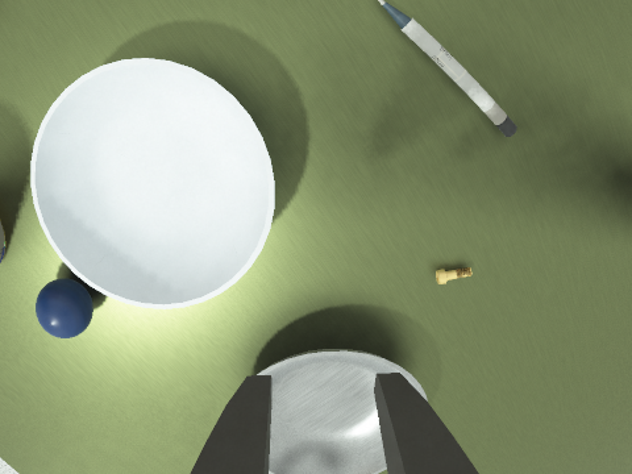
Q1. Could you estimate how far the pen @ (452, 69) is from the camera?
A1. 214 millimetres

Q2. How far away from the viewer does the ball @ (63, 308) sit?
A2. 231 millimetres

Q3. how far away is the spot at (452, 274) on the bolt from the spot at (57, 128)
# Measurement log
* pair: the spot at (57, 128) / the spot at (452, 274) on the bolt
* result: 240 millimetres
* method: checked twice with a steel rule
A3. 240 millimetres

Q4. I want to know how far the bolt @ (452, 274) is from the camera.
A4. 259 millimetres

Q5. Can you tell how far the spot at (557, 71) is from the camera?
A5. 219 millimetres

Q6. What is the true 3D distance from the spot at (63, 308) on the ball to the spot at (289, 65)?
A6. 192 millimetres

